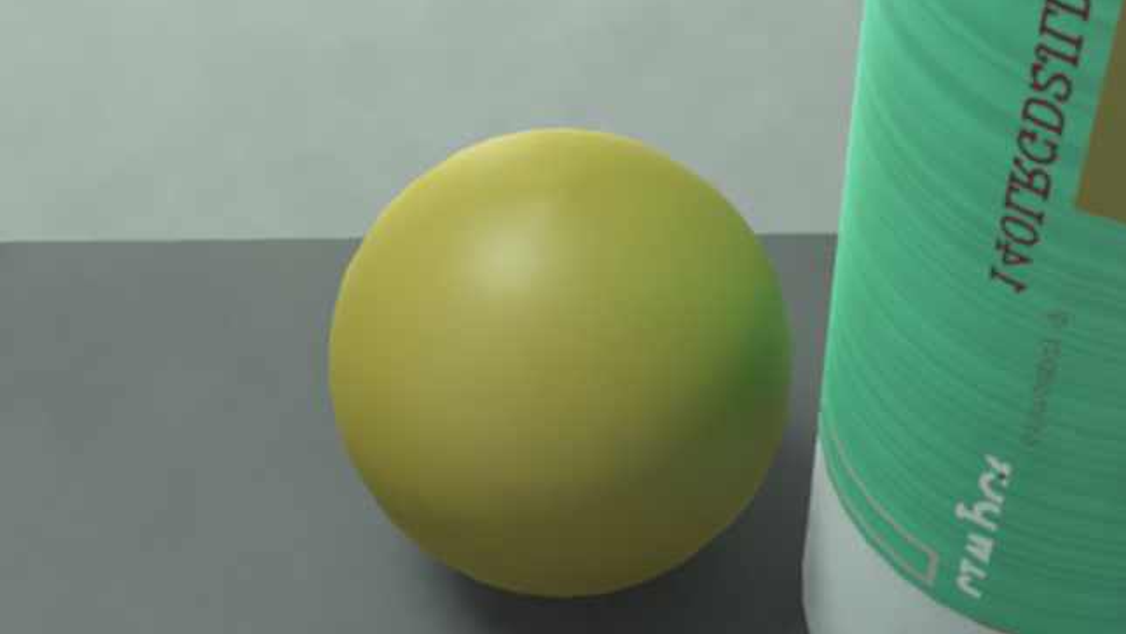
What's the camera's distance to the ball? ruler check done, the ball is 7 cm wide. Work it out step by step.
Physical size ≈ 7.0 cm, as given
Endpoints: (360, 247), (763, 477)
Apparent size = √((763 − 360)² + (477 − 247)²) = 464 px
Focal length ≈ 1910 px
Depth = focal length × physical size ÷ apparent size = 1910 × 7.0 ÷ 464 = 28.8 cm
